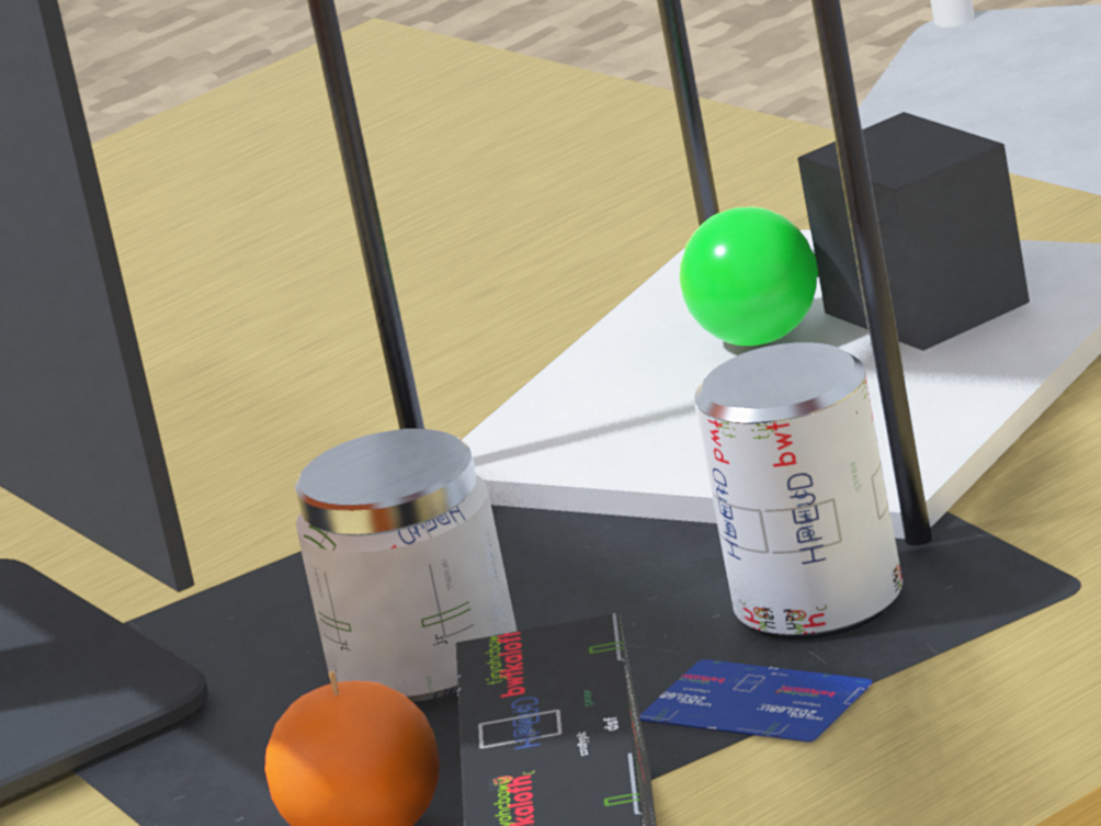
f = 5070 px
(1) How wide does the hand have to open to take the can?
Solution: I'd say 7 centimetres.
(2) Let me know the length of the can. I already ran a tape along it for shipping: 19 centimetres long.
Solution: 19 centimetres.
